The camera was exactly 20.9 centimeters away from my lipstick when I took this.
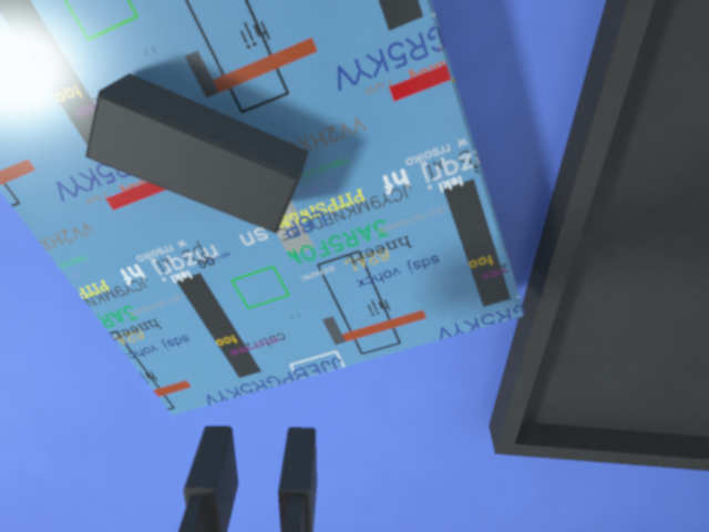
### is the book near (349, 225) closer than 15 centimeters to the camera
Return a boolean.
false

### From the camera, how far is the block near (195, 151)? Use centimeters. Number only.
15

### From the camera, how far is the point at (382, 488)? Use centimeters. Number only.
29.7

